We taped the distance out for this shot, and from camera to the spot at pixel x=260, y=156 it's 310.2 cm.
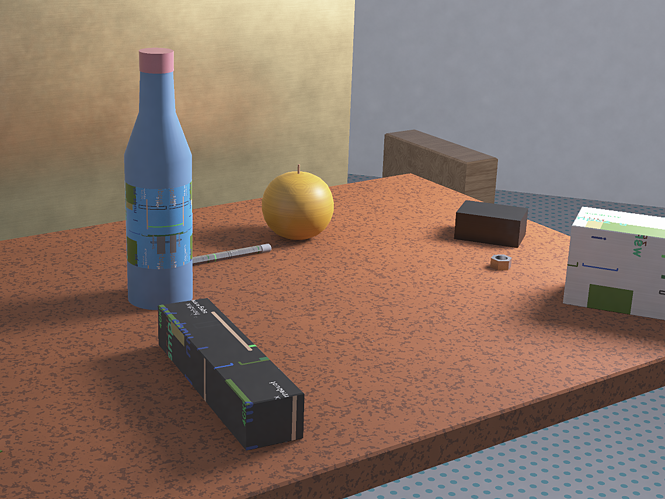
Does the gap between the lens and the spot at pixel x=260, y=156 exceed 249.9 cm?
yes
